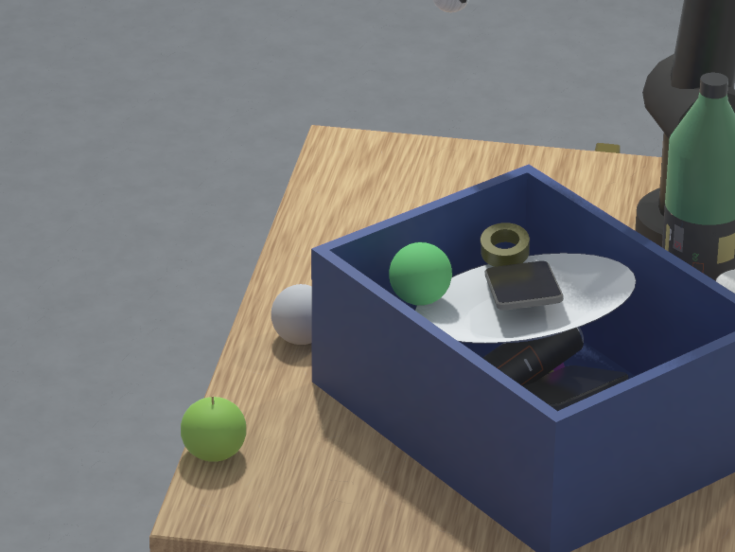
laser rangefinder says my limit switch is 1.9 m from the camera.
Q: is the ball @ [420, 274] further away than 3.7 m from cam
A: no
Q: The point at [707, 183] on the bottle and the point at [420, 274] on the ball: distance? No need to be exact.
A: 0.3 m
